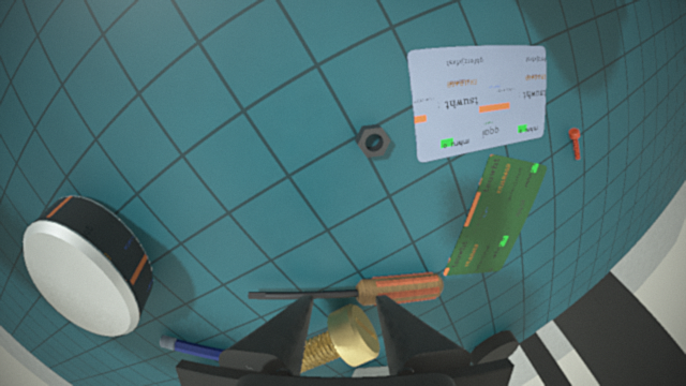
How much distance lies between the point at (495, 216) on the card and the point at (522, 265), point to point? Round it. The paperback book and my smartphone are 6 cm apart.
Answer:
roughly 7 cm
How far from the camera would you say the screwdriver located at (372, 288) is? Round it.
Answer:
Approximately 16 cm.
